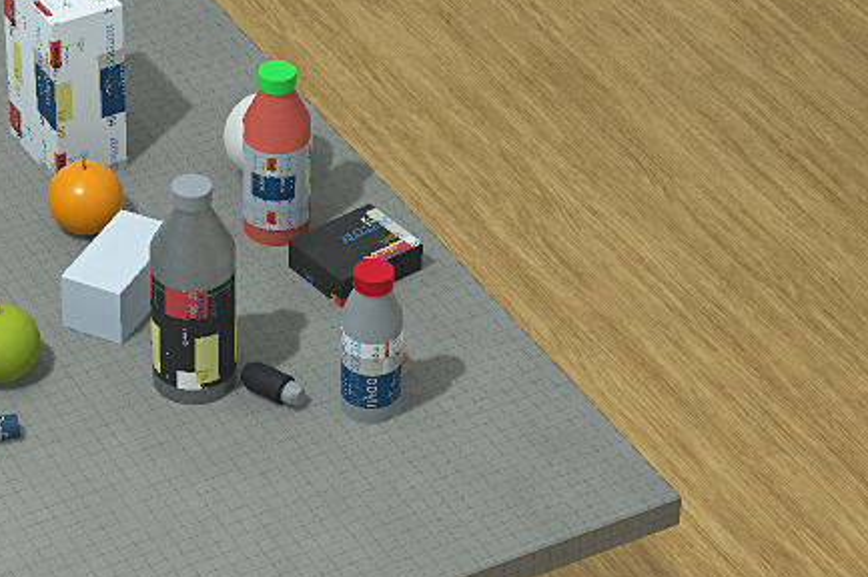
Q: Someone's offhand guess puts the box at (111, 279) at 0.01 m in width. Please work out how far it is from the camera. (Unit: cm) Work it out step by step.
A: Physical size: about 6.5 cm
Edges: (66, 269), (149, 281)
Apparent size = sqrt((149 - 66)^2 + (281 - 269)^2) = 84 px
Focal length: about 3250 px
Distance from the camera = focal length * physical size / apparent size = 3250 * 6.5 / 84 = 251.5 cm
